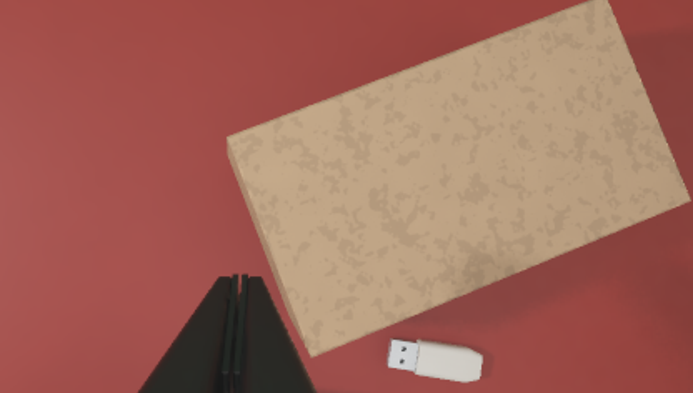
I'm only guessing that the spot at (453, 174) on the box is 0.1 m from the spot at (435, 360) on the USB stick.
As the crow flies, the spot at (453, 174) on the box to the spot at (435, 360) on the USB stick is 0.11 m.
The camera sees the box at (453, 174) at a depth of 0.24 m.
